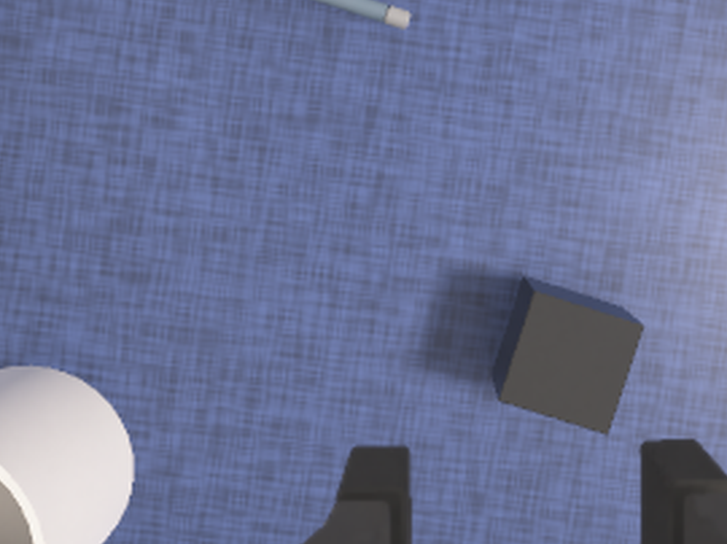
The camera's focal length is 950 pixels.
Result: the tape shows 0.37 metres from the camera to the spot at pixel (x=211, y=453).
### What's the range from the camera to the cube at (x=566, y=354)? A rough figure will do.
0.32 metres

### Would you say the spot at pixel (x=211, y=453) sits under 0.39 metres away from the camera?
yes

